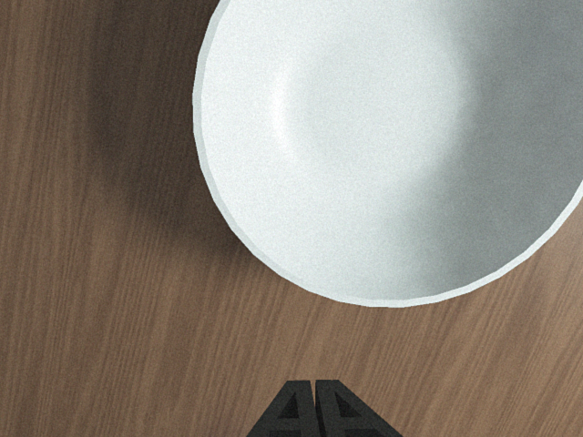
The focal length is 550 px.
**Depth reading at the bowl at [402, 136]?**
around 231 mm

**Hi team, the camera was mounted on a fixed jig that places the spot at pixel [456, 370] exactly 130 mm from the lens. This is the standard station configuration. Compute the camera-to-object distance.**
130 mm

